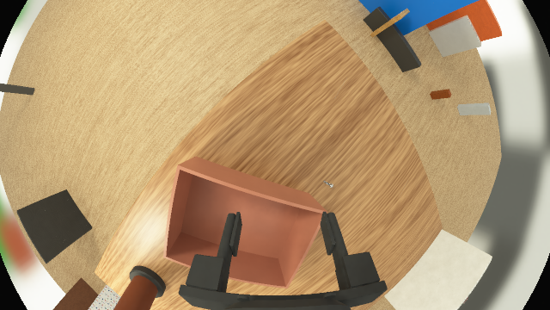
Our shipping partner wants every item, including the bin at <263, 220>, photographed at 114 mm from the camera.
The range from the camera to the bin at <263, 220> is 288 mm.
